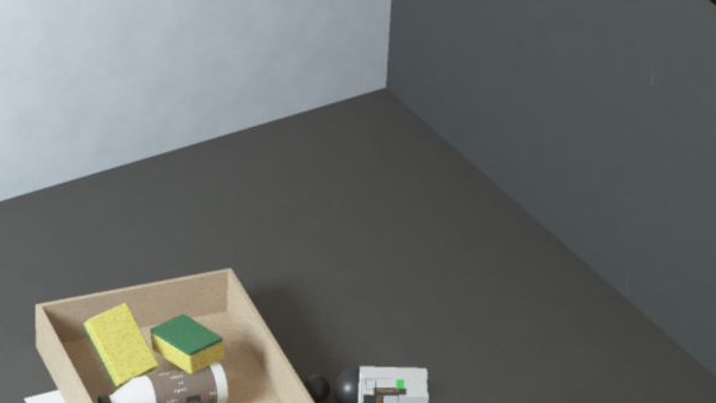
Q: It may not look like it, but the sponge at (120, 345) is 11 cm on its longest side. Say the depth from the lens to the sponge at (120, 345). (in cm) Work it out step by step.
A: Physical span = 11.0 cm, as given
Edges: (103, 313), (137, 377)
Apparent span = sqrt((137 - 103)^2 + (377 - 313)^2) = 72 px
Focal length: about 3360 px
Depth = focal length * physical span / apparent span = 3360 * 11.0 / 72 = 513.3 cm
